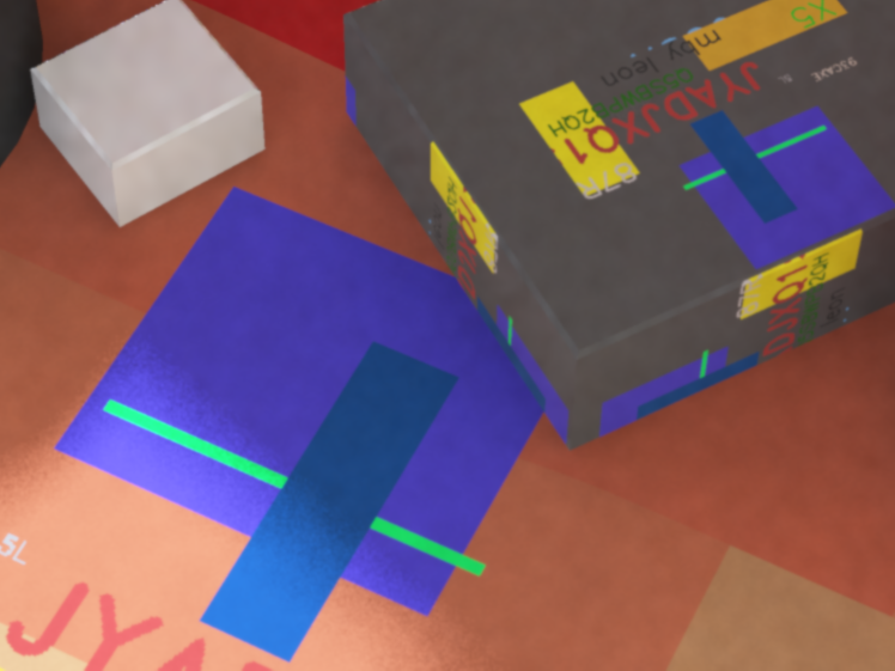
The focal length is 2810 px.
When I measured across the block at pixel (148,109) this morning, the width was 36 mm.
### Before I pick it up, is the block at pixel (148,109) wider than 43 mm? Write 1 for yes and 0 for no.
0

